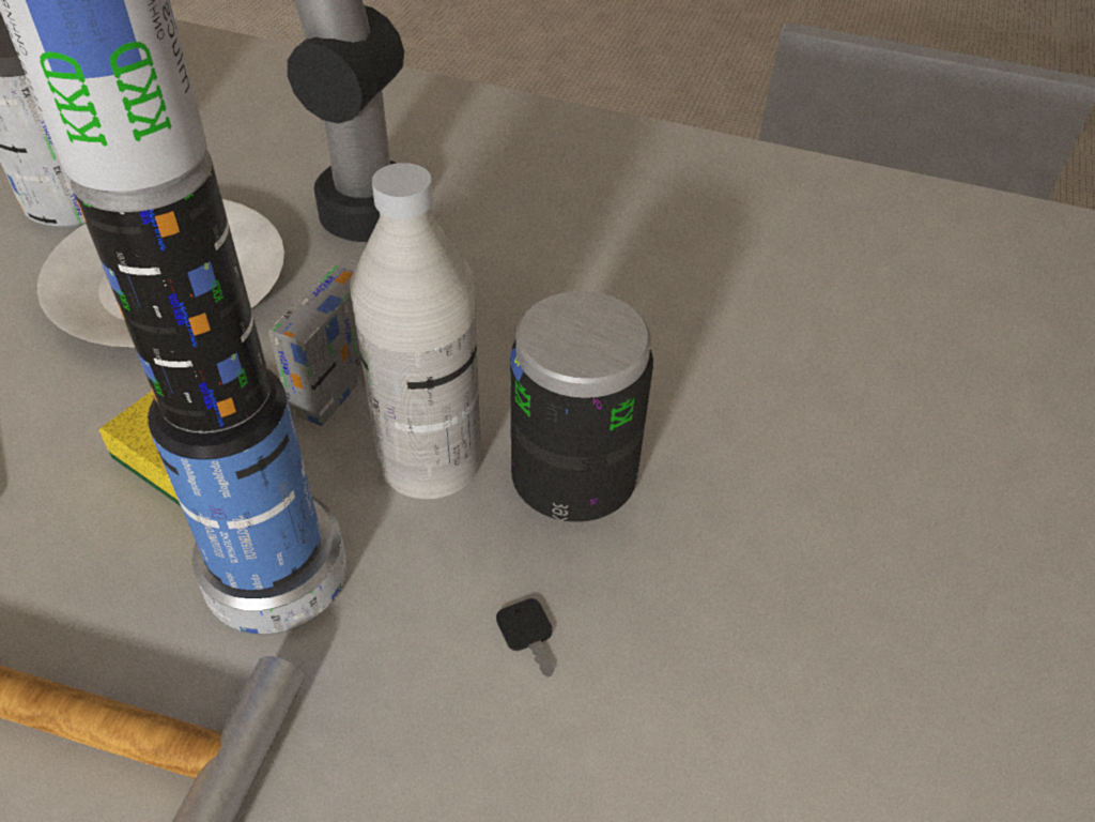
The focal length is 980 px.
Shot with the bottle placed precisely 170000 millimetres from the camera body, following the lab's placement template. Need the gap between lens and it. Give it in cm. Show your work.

170000 millimetres can't be right, so I'll go by the picture.
Actual size ≈ 6.6 cm
Edge pixels: (359, 339), (475, 321)
Size in the image = √((475 - 359)² + (339 - 321)²) = 117 px
Depth = focal length · actual size / size in the image = 980 · 6.6 / 117 = 55.3 cm
